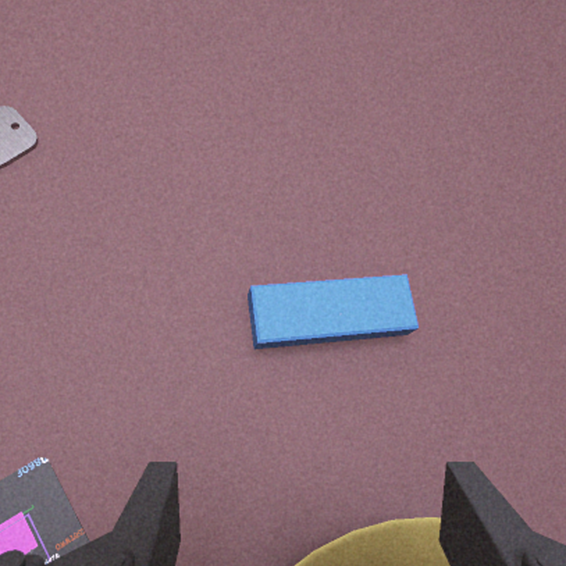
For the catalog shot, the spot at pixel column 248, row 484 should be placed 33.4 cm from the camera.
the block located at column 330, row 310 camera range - 23.3 cm
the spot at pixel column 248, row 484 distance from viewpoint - 21.7 cm
